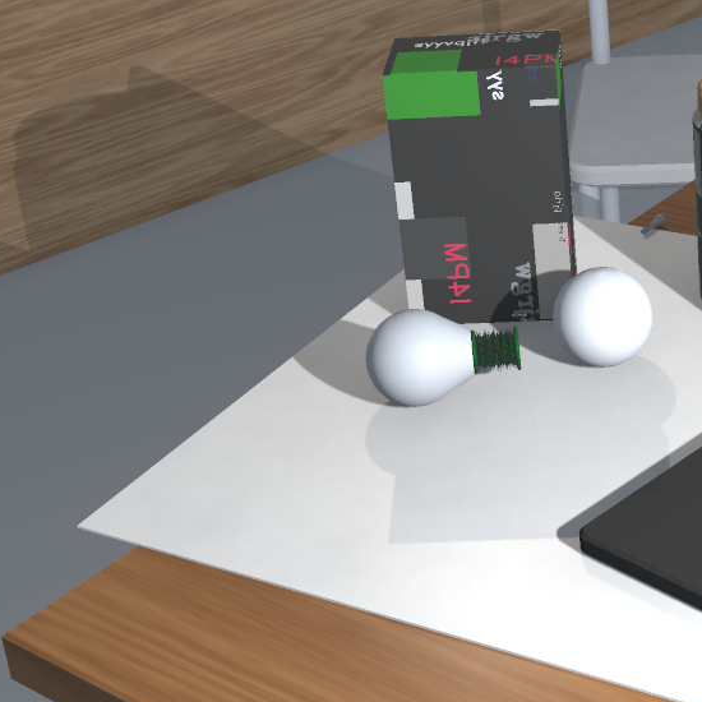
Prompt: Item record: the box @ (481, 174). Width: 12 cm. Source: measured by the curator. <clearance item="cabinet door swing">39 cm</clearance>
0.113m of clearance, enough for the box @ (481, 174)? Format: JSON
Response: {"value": false}

